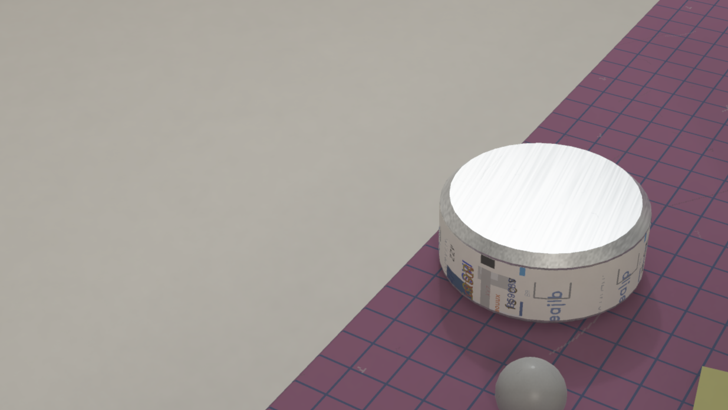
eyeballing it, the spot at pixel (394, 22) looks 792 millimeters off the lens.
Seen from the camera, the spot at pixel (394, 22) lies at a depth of 2103 millimeters.
